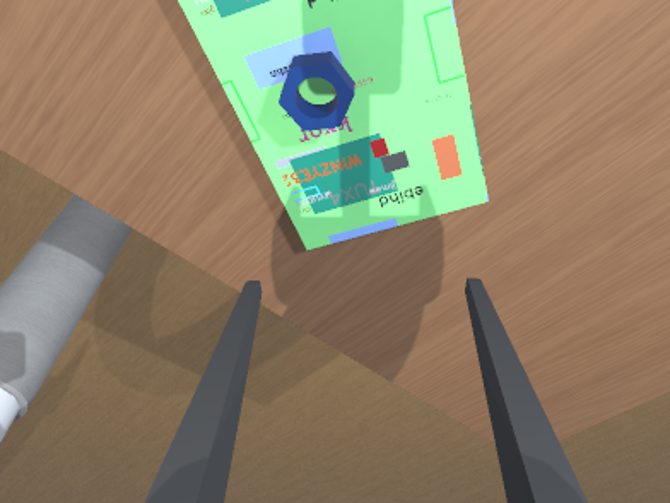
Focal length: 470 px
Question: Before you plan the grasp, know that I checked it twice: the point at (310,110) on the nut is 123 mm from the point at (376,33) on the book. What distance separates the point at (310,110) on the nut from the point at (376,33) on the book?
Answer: 123 mm.

